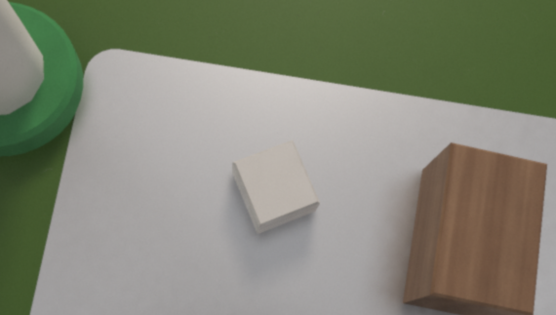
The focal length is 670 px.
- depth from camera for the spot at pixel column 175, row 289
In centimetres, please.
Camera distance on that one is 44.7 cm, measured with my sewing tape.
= 44.7
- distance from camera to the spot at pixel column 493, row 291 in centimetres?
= 39.3
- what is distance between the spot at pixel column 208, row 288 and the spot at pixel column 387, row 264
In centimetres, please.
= 12.5
